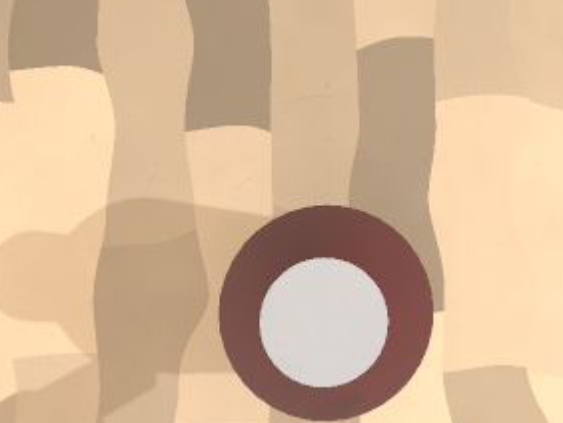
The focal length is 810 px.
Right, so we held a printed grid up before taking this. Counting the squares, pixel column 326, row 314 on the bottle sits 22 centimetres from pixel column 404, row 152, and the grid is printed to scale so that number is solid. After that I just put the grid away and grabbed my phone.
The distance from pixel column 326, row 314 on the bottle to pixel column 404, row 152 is 22 centimetres.
